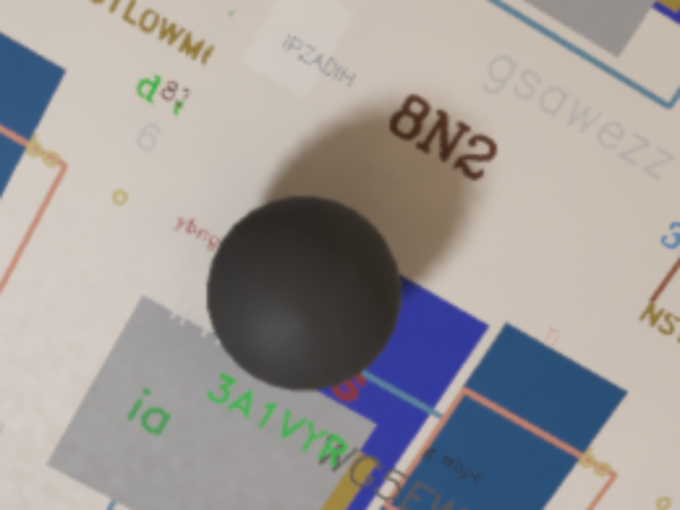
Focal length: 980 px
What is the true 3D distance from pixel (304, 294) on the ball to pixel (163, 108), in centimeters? 7.2
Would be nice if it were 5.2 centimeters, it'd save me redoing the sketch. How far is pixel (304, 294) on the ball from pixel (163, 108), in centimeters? 7.2
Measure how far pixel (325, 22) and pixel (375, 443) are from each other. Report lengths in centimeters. 12.1
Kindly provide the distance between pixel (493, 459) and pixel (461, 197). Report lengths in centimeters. 7.8
